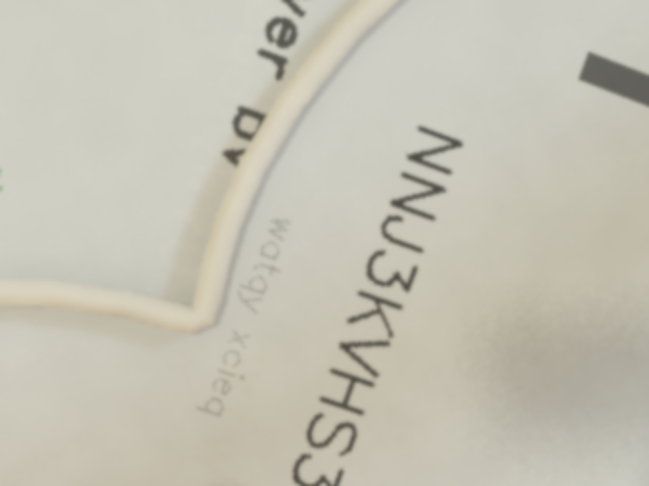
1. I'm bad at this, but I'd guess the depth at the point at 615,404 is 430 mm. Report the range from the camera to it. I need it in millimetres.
229
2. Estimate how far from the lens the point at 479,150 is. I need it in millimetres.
221
